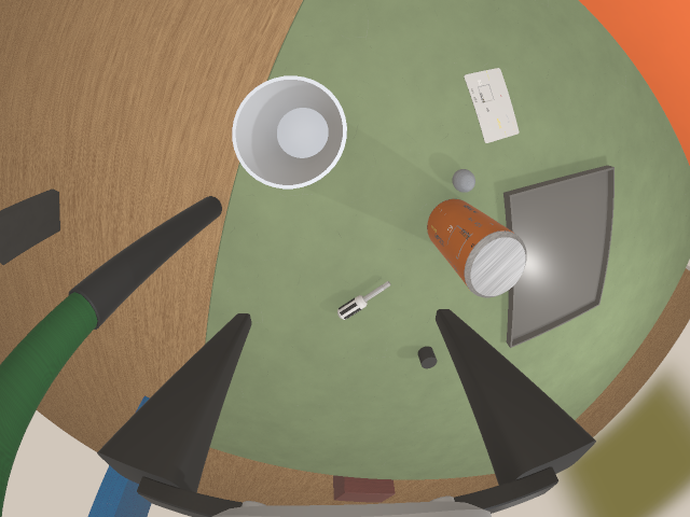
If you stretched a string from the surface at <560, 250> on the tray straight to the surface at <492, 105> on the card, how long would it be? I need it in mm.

about 245 mm

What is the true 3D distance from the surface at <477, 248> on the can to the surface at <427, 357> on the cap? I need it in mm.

about 238 mm

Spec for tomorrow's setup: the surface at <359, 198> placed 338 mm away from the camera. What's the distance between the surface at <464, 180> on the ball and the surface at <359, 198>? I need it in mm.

about 120 mm

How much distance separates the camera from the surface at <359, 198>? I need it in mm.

about 318 mm

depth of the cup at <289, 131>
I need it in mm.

about 280 mm

